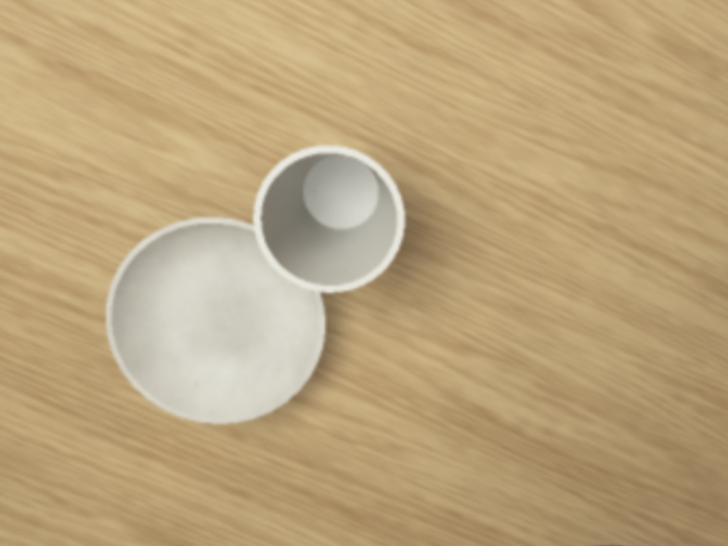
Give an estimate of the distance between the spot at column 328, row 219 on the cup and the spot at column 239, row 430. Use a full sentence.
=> From the spot at column 328, row 219 on the cup to the spot at column 239, row 430 it is 0.143m.
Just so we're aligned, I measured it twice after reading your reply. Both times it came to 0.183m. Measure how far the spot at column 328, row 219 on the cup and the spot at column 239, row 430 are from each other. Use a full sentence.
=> Between the spot at column 328, row 219 on the cup and the spot at column 239, row 430, the distance is 0.183m.
